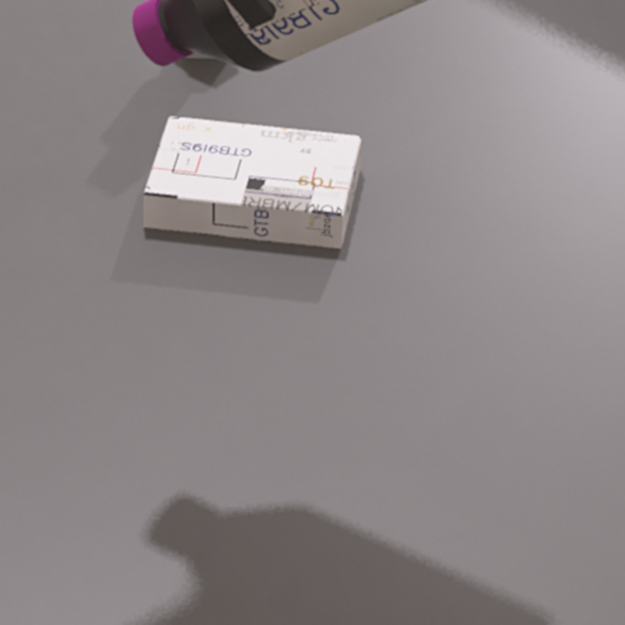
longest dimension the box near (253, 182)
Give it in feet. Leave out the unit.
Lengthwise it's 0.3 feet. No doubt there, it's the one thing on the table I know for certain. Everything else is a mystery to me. 0.3
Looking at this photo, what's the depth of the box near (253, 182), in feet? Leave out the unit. 4.5
